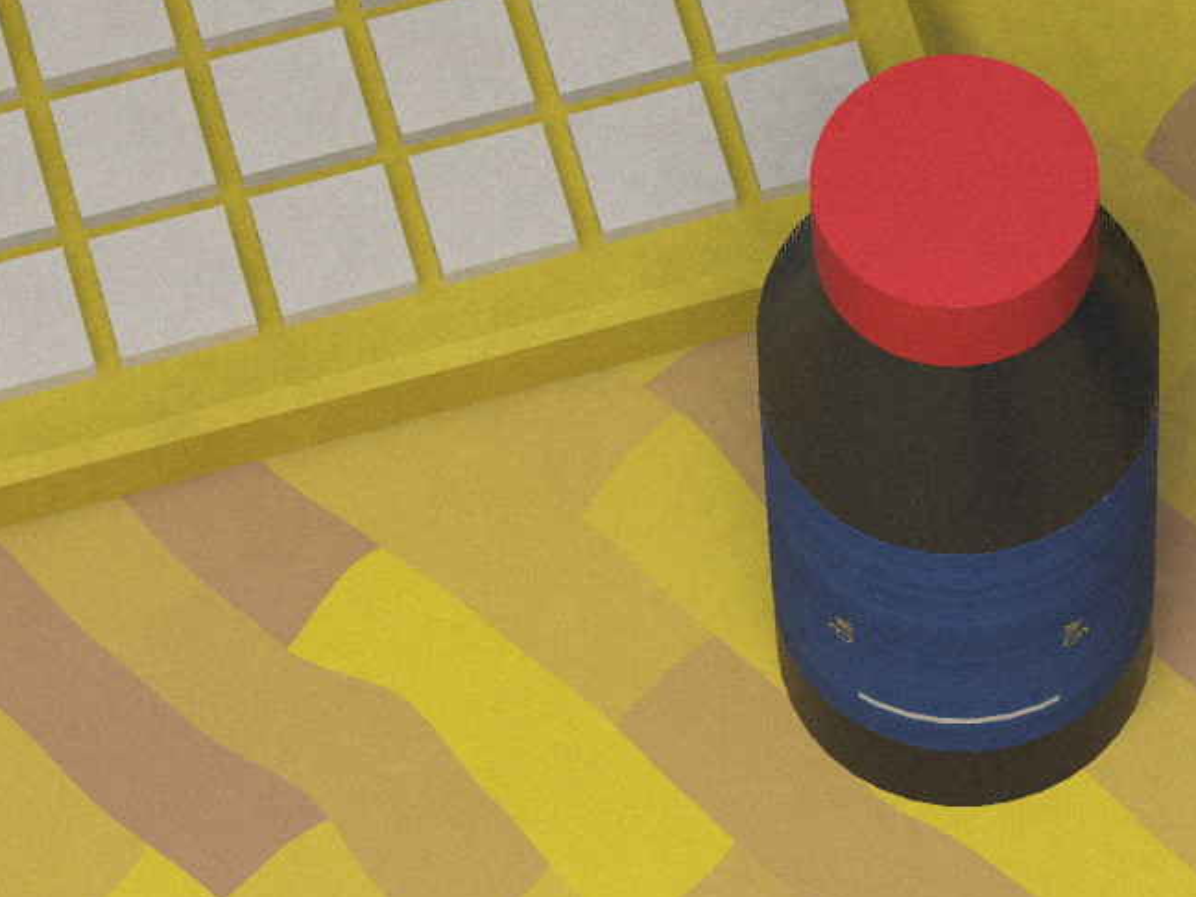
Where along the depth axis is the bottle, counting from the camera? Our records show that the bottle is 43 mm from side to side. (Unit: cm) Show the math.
True size = 4.3 cm (your figure)
Opposite edges: (761, 430), (1158, 430)
Size in pixels = 1158 - 761 = 397 px
Focal length: about 8650 px
Depth = focal length * true size / size in pixels = 8650 * 4.3 / 397 = 93.7 cm
